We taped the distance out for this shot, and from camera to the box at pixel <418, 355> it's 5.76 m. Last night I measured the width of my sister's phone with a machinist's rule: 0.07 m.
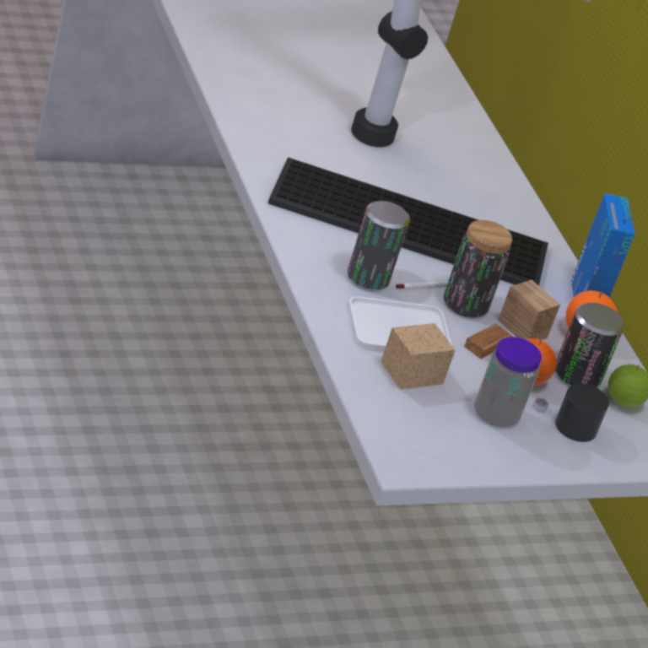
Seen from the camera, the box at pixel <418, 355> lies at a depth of 5.76 m.
